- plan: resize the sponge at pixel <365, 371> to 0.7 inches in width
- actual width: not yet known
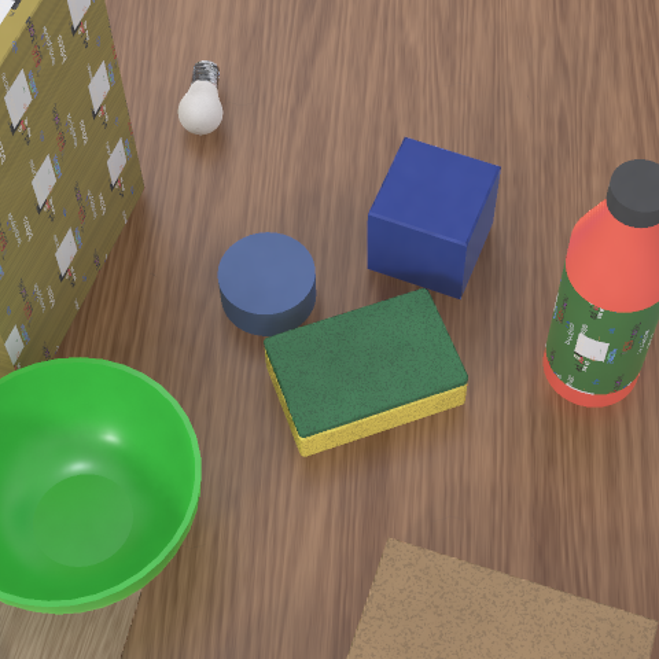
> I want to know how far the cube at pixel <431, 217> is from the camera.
31.4 inches.
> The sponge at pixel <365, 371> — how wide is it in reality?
2.7 inches.
